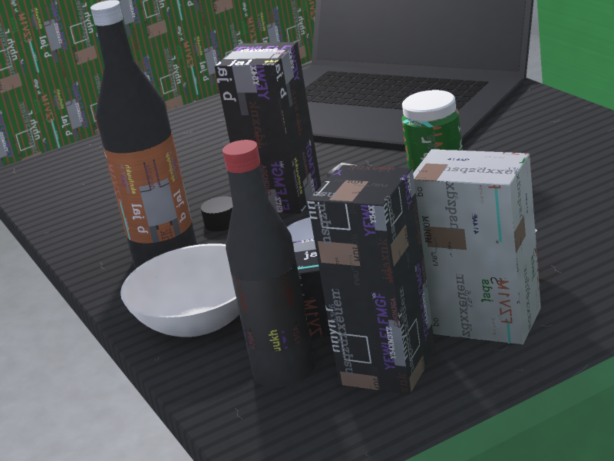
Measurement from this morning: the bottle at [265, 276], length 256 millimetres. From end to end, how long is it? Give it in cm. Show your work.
True span = 25.6 cm (your figure)
Answer: 25.6 cm
